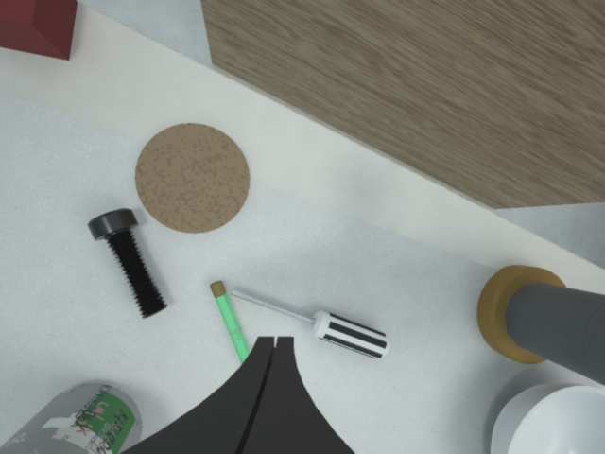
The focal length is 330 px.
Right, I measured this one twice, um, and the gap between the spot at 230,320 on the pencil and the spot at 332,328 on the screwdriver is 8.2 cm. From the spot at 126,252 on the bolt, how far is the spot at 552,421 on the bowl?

I get 41.8 cm.

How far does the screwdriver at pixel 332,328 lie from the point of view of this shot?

The depth is 26.9 cm.

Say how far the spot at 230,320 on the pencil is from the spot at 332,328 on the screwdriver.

Based on your figure, 8.2 cm.

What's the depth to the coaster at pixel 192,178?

The depth is 26.6 cm.

